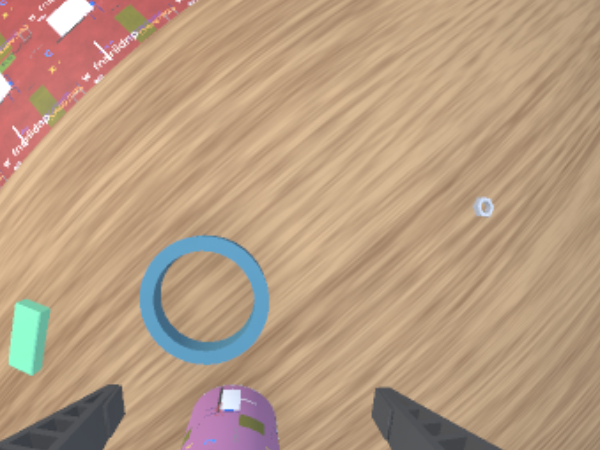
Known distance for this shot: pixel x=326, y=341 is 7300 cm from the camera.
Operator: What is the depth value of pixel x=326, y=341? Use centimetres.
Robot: 7300 cm can't be right. It looks like about 30.5 cm.
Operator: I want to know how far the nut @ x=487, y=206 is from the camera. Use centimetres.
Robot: 32 cm
